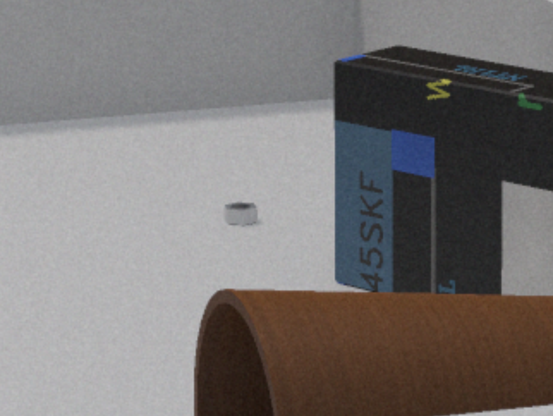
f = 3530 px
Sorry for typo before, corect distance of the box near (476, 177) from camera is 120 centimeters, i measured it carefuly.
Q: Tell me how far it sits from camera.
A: 120 centimeters
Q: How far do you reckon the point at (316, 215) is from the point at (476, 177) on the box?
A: around 15.7 centimeters
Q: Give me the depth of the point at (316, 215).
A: around 134.8 centimeters
